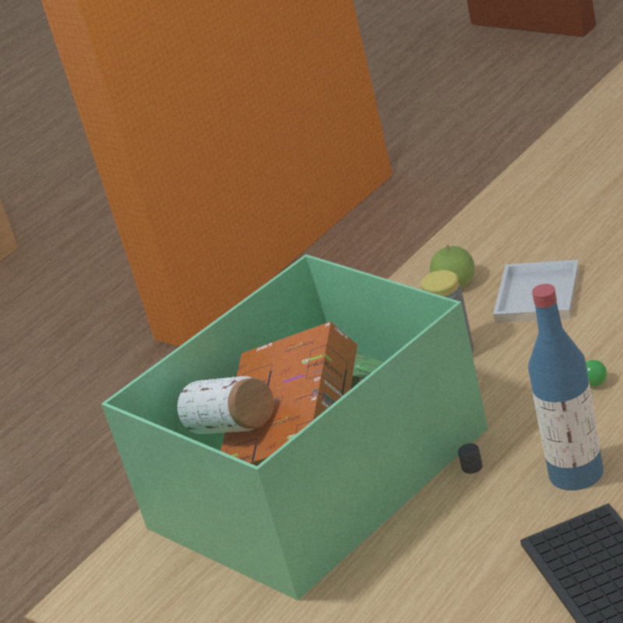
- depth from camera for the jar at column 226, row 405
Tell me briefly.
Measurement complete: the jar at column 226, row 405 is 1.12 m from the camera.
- Using the given value, 1.12 m.
